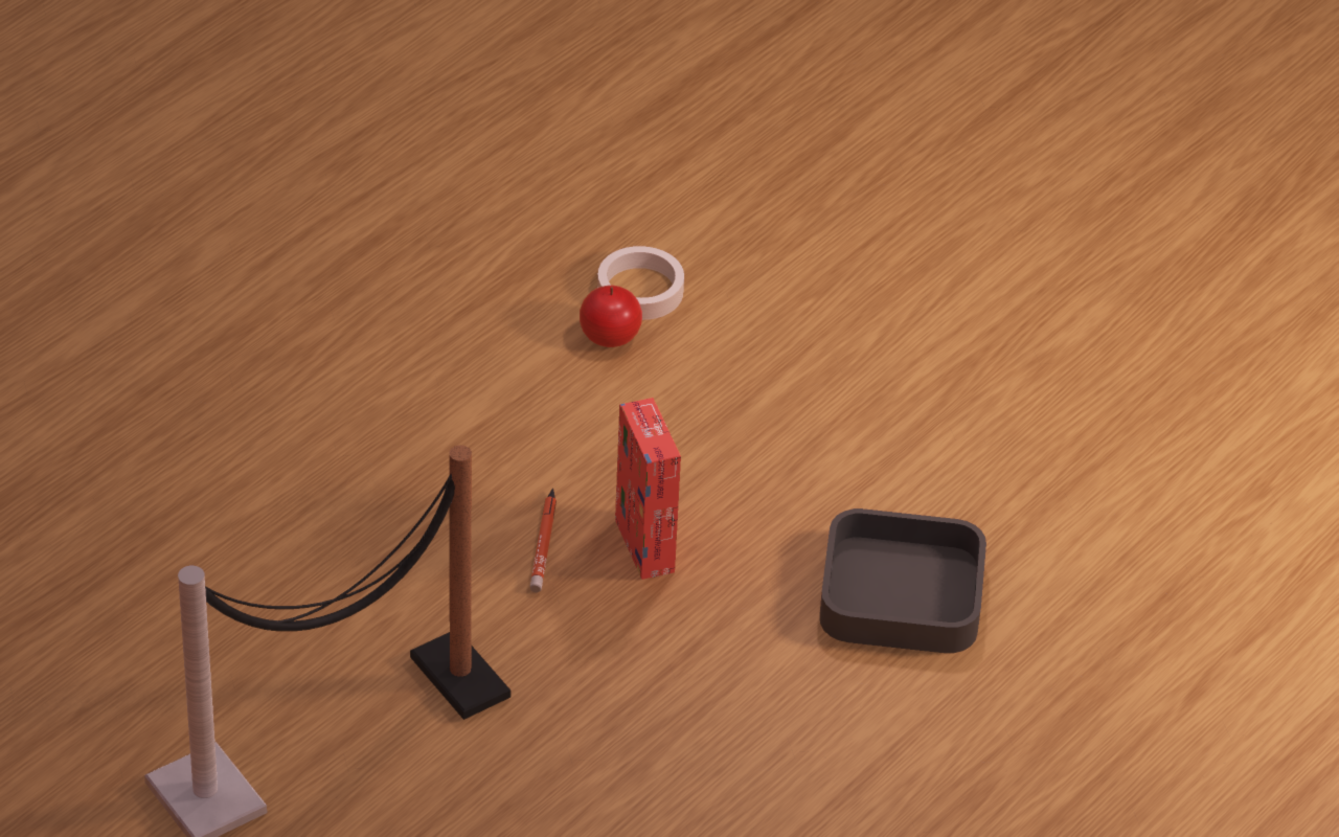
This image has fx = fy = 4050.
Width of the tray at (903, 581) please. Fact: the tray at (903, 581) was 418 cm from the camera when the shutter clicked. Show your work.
Distance from the camera ≈ 418.0 cm (from the question)
Edges: (824, 572), (981, 589)
Span in the image = √((981 − 824)² + (589 − 572)²) = 158 px
Physical span = distance from the camera × span in the image / focal length = 418.0 × 158 / 4050 = 16.3 cm
